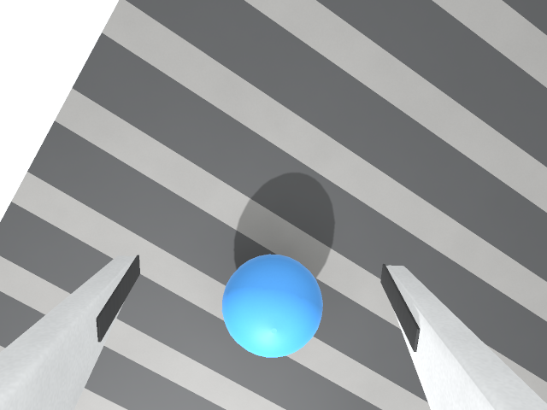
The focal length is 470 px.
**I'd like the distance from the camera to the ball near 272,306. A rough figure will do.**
about 24cm

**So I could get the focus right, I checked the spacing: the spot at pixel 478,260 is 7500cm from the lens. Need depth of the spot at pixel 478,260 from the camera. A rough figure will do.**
About 30cm, going by the photo. Is 7500cm a typo?

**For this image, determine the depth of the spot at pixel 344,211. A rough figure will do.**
about 28cm

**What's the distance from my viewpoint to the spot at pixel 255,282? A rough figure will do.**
about 25cm

